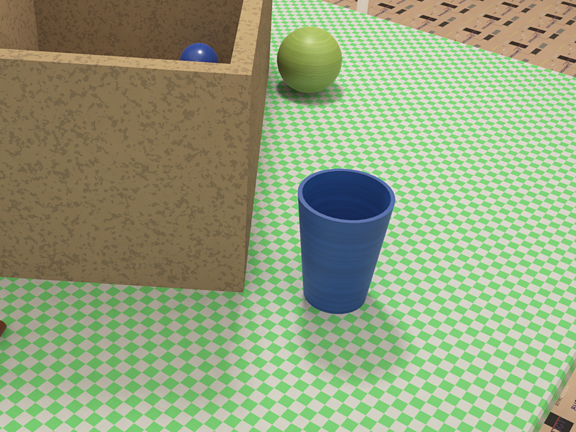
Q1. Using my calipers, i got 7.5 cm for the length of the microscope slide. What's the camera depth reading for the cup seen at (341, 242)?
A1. 53.2 cm.

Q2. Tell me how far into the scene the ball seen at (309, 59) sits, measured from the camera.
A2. 81 cm.

